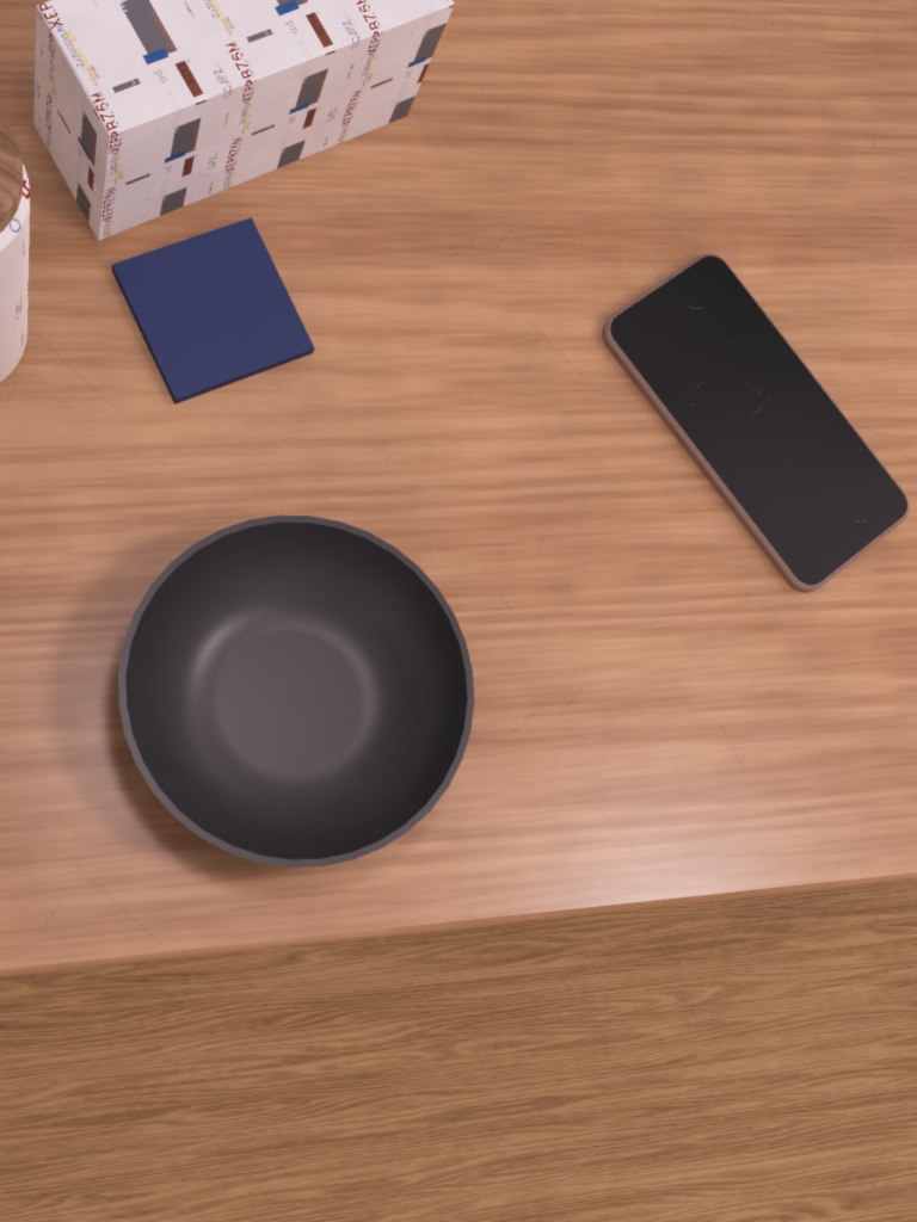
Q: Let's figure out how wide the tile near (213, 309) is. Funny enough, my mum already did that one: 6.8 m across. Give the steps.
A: 6.8 m can't be right, so I'll go by the picture.
Distance from the camera ~ 74.9 cm
Edges: (144, 340), (279, 277)
Size in the image = sqrt((279 - 144)**2 + (340 - 277)**2) = 149 px
Focal length ~ 1710 px
Physical size = distance from the camera * size in the image / focal length = 74.9 * 149 / 1710 = 6.5 cm
